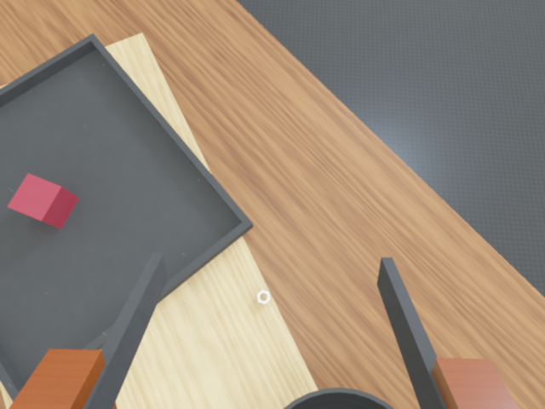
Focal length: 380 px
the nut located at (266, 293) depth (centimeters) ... 30.6
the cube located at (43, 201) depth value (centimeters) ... 29.4
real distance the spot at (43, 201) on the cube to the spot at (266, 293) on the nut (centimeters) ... 19
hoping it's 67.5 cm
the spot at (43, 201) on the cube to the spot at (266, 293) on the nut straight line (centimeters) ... 19
